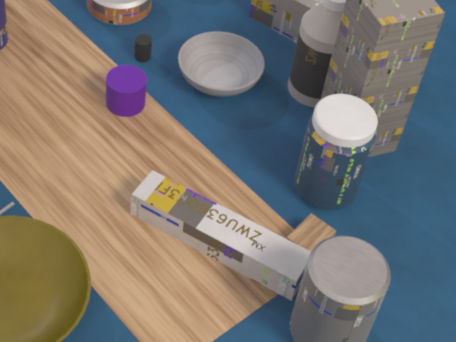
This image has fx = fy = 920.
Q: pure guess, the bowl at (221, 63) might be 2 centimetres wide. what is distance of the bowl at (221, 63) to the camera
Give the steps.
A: Physical span ≈ 10.2 cm
Endpoints: (179, 64), (263, 64)
Span in the image = 263 - 179 = 84 px
Depth = focal length * physical span / span in the image = 920 * 10.2 / 84 = 111.7 cm
